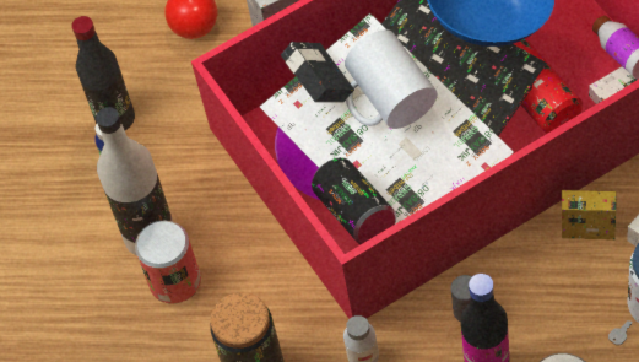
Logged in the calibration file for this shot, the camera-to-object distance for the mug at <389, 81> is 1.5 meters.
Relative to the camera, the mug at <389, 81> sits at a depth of 1.5 meters.
